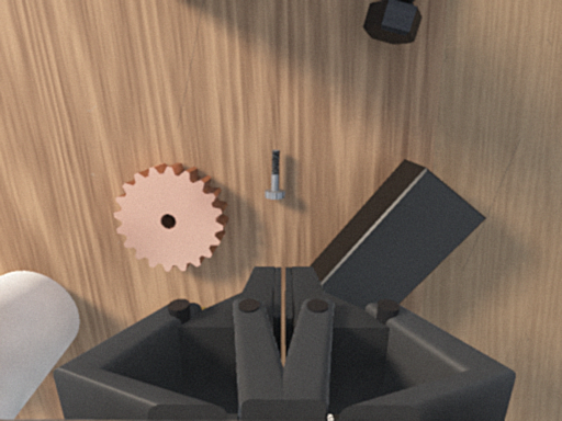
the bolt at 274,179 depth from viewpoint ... 155 millimeters.
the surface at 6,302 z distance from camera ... 152 millimeters.
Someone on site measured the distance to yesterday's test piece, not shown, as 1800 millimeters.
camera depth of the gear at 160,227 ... 156 millimeters.
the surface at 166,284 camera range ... 180 millimeters.
